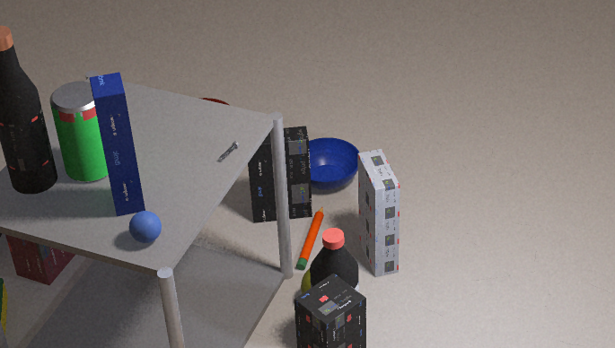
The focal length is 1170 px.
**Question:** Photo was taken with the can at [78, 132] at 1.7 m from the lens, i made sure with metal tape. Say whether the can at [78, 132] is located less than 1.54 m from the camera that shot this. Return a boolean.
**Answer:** false

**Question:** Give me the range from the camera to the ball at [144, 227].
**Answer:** It's 1.63 m away.

